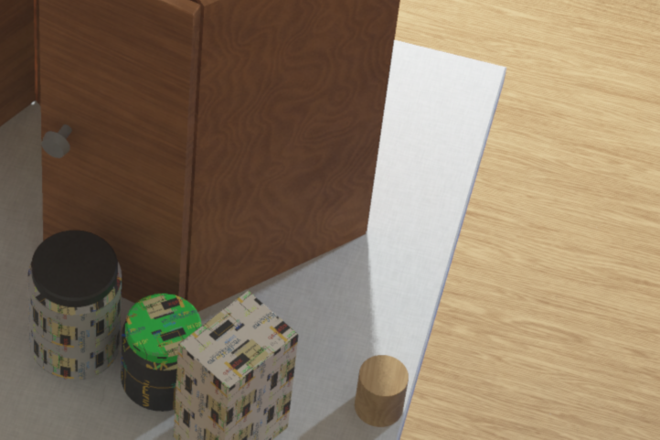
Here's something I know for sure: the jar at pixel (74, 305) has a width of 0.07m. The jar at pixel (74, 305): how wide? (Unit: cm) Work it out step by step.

True size = 7.0 cm, as given
There's nothing to calculate: the width is 7.0 cm.
